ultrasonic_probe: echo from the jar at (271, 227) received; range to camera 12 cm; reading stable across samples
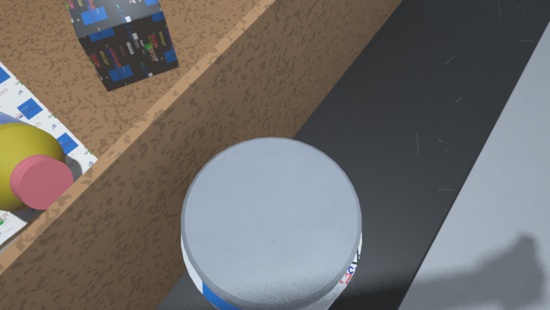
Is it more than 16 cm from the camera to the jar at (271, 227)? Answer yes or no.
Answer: no
